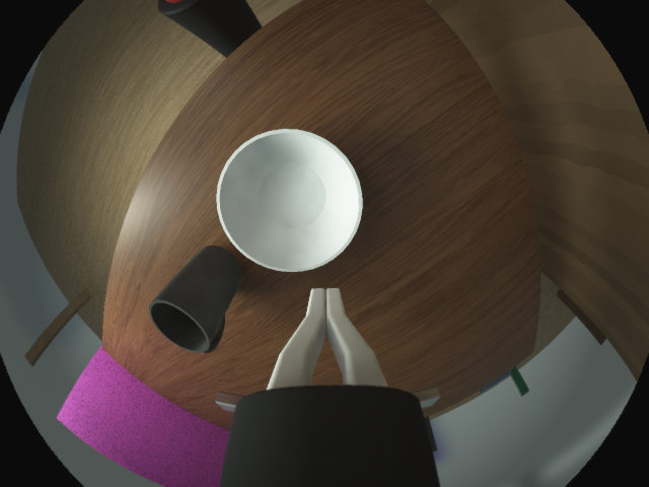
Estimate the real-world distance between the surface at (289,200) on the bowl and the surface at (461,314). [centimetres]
They're about 30.4 centimeters apart.
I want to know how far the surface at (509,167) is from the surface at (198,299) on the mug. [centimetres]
I'd say 36.2 centimeters.
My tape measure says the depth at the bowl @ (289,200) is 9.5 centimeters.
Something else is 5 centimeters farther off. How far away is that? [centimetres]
Going by the figure you gave, it's 14.5 centimeters.
